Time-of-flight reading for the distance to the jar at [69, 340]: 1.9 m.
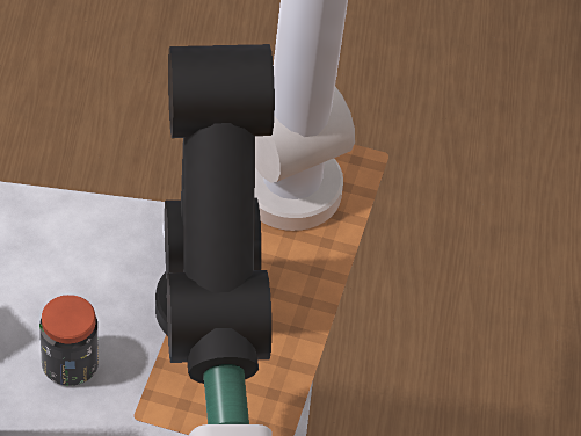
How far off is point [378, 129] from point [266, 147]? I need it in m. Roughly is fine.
1.1
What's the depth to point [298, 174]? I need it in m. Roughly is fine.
2.1
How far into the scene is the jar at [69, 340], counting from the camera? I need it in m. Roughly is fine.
1.9
